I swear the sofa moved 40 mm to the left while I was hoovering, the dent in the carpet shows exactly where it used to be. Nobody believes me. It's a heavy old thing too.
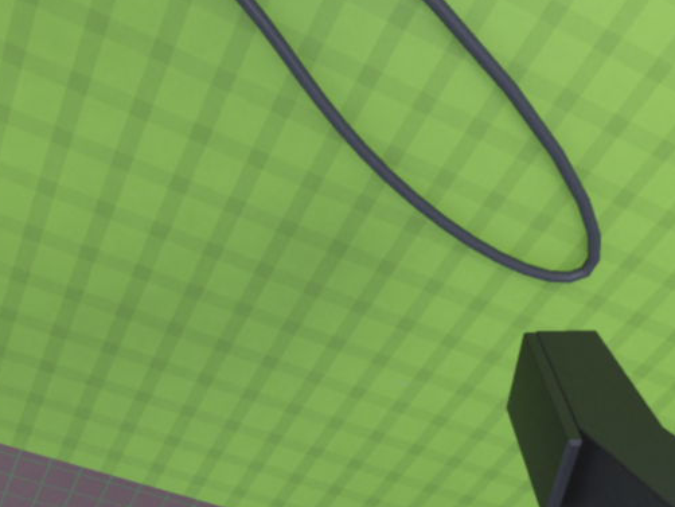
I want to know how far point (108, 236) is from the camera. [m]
0.237 meters
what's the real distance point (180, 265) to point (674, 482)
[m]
0.187 meters
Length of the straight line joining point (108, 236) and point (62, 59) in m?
0.062 meters
